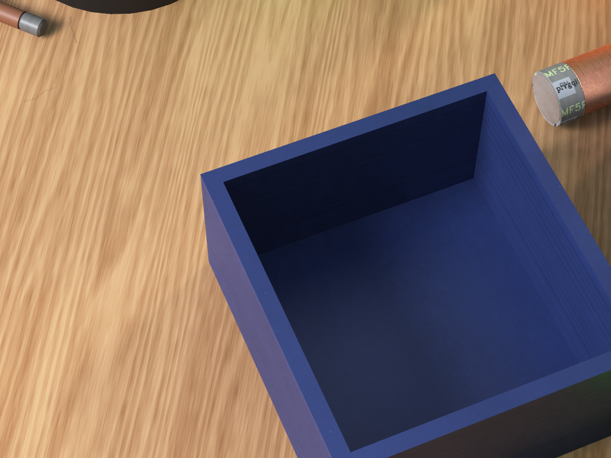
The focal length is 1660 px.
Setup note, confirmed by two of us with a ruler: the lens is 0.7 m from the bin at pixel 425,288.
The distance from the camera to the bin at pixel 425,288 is 0.7 m.
